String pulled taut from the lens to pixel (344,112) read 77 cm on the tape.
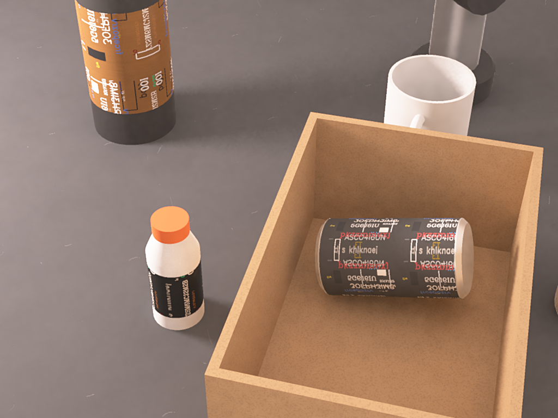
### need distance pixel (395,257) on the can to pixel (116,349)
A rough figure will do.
18 cm

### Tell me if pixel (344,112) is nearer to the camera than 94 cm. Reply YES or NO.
YES

